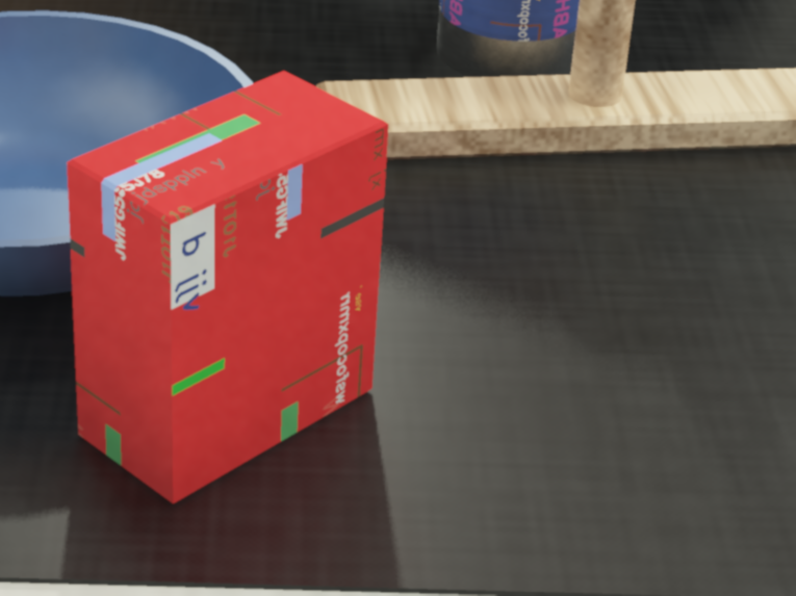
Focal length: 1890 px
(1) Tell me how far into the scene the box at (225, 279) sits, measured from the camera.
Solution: 390 millimetres
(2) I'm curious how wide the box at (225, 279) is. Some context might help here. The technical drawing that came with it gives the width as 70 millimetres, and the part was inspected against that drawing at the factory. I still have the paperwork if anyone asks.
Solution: 70 millimetres
